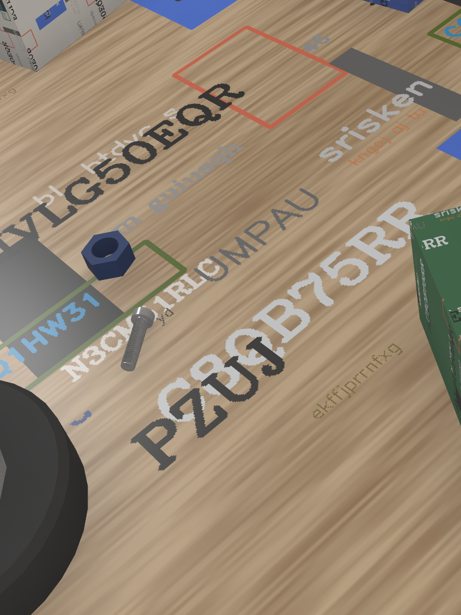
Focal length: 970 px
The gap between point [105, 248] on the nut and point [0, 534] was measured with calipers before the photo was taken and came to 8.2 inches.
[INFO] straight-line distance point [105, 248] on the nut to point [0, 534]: 8.2 inches.
